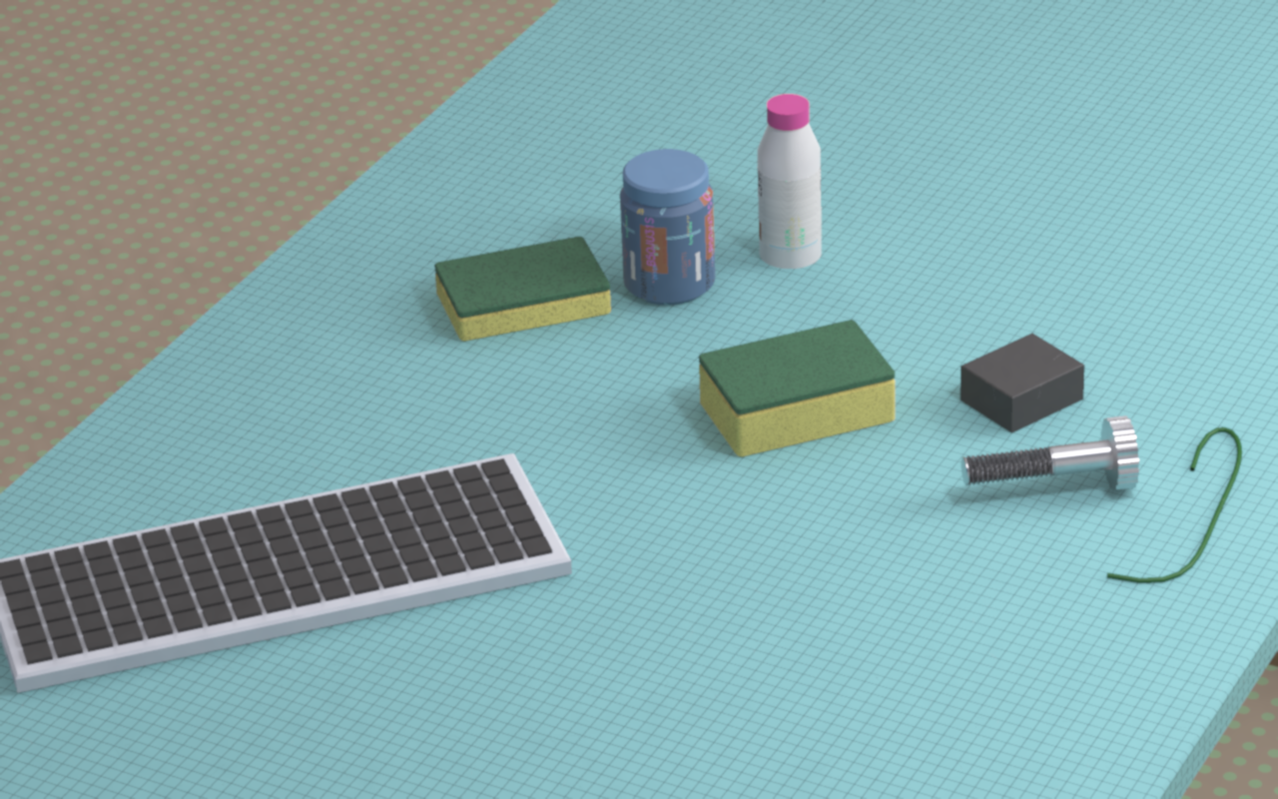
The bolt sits 263 cm from the camera.
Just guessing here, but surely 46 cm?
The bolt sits 263 cm from the camera.
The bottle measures 4 cm across.
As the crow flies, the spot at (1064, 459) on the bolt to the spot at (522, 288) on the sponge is 43 cm.
